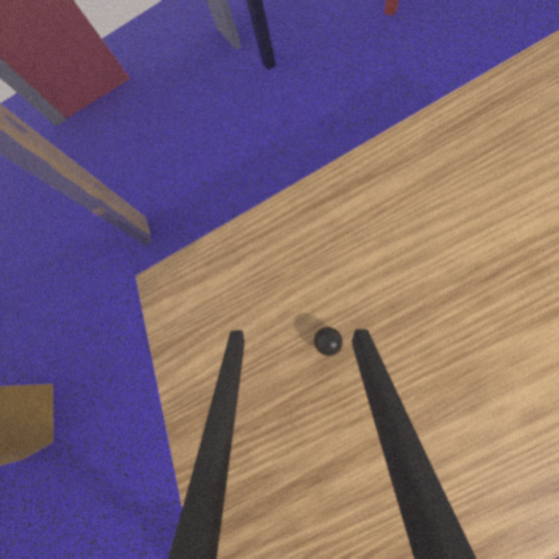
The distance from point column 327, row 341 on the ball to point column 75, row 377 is 145.6 centimetres.
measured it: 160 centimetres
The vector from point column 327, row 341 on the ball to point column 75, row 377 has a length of 160 centimetres.
